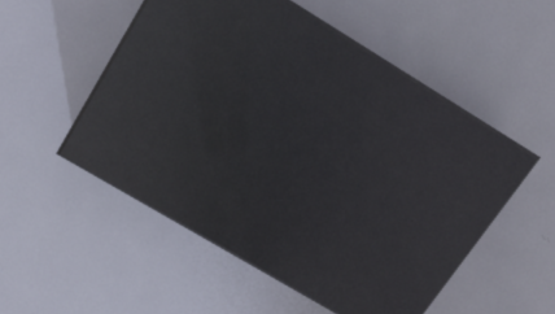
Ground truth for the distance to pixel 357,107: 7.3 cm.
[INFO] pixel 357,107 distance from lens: 7.3 cm
